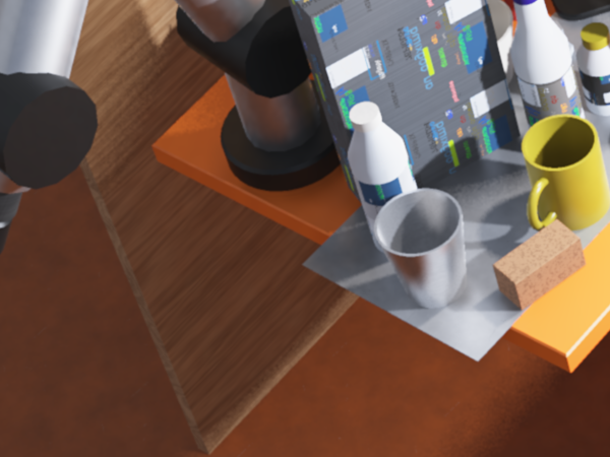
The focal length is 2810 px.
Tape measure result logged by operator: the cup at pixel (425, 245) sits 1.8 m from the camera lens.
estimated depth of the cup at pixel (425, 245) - 1.8 m.
